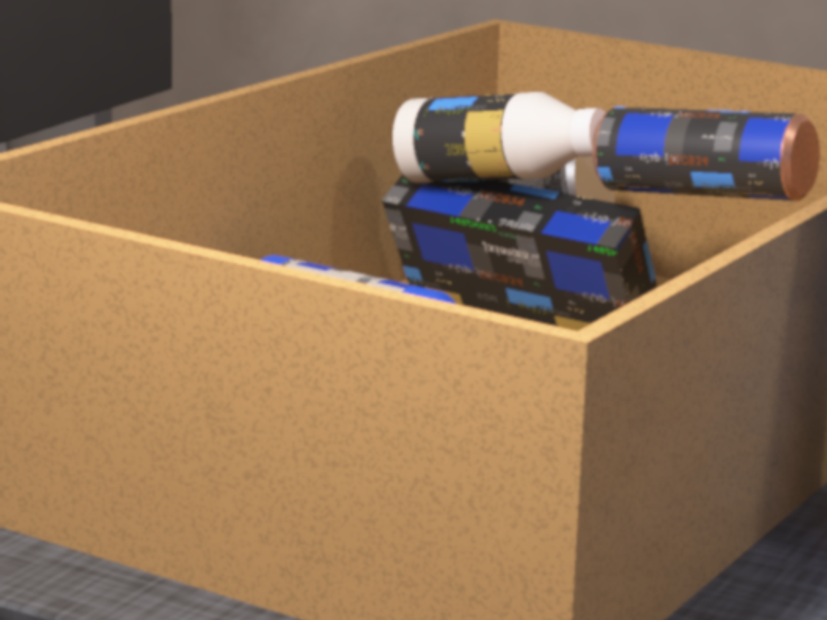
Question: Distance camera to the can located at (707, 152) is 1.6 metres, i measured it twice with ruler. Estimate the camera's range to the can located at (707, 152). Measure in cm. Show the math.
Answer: Distance from the camera = 160.0 cm, as given
No estimate is needed, so the answer is 160.0 cm.
